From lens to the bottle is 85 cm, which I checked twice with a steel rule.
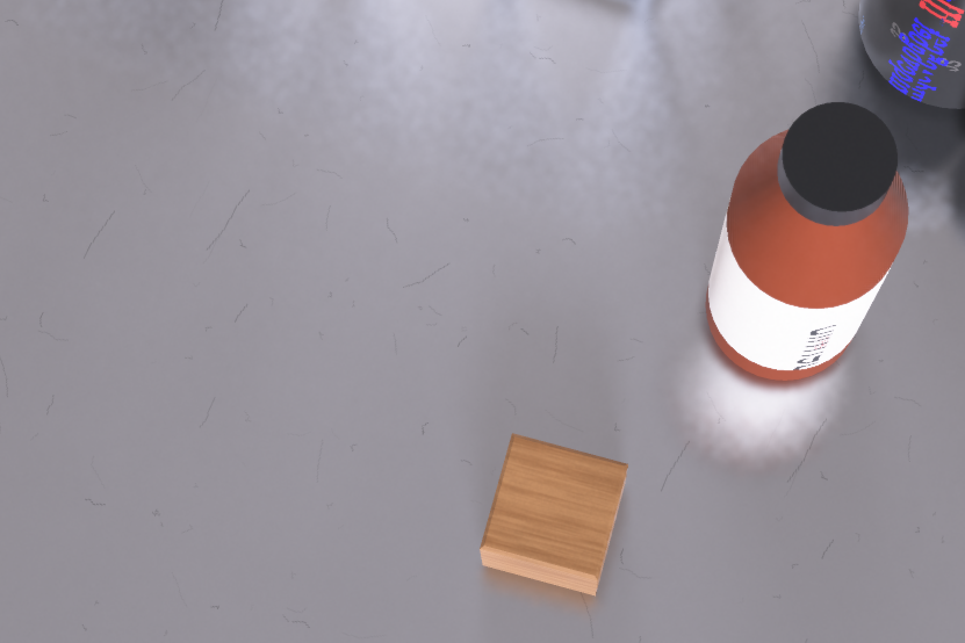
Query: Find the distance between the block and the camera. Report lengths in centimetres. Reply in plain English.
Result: Depth: 95 cm.
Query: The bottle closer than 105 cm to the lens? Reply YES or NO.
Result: YES
